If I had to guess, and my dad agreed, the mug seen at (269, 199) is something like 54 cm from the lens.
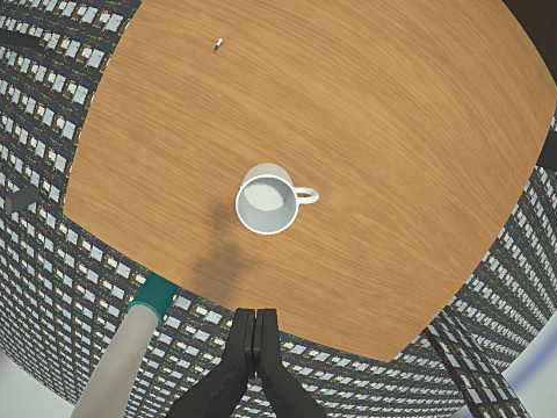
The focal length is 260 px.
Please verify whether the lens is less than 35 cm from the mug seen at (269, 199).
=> No
